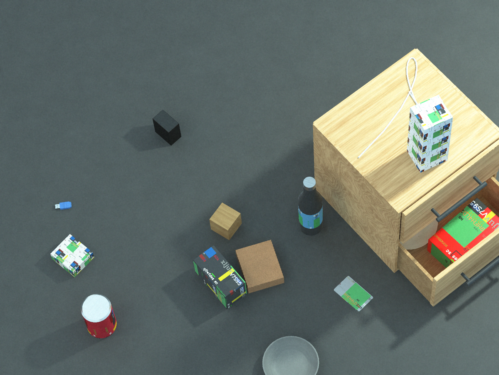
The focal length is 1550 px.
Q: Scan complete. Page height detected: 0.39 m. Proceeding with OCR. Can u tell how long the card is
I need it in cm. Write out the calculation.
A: Depth ≈ 383.3 cm
Endpoints: (341, 282), (366, 304)
Size in the image = √((366 - 341)² + (304 - 282)²) = 33 px
Real size = depth · size in the image / focal length = 383.3 · 33 / 1550 = 8.2 cm
